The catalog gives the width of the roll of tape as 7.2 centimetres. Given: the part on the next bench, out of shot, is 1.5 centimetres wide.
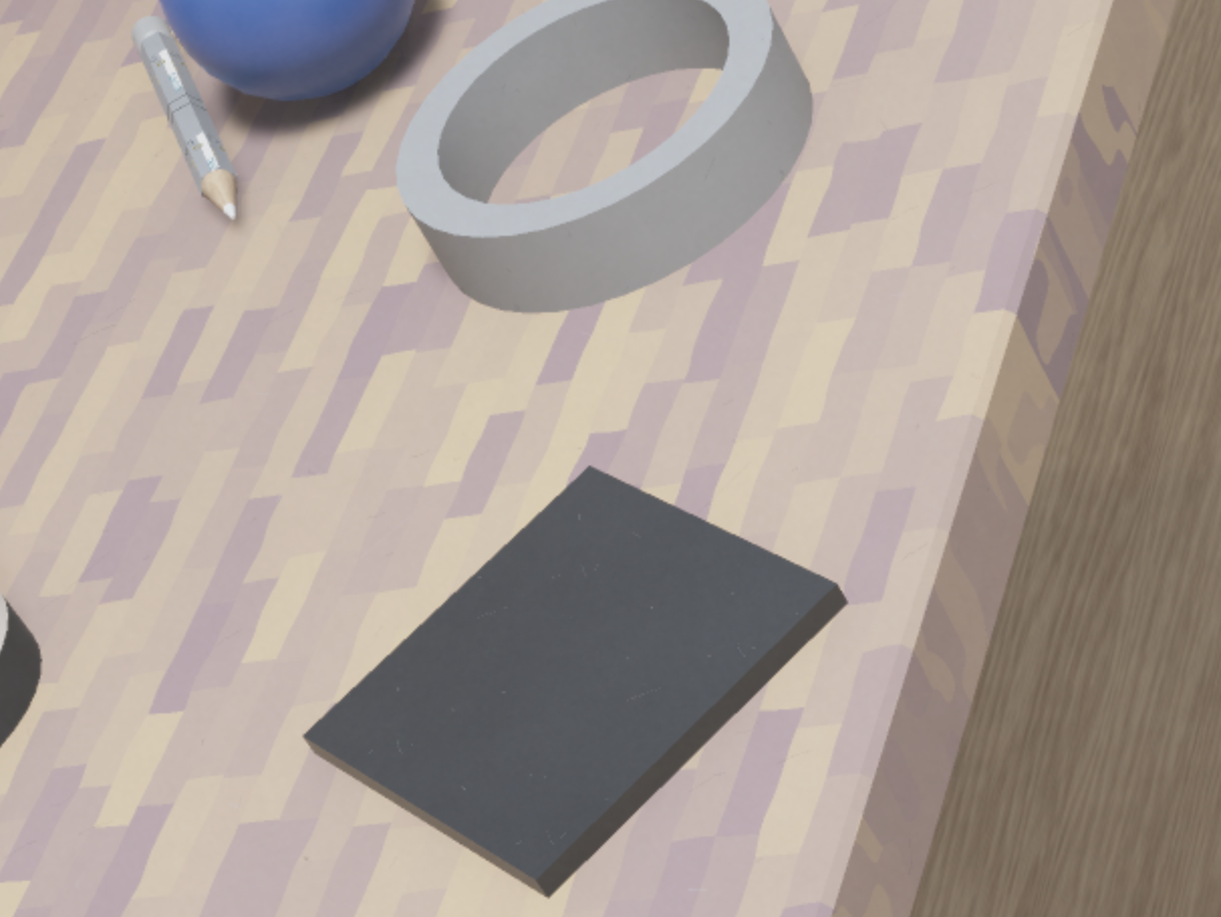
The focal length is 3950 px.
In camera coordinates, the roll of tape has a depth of 67.6 centimetres.
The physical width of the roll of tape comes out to 7.2 centimetres.
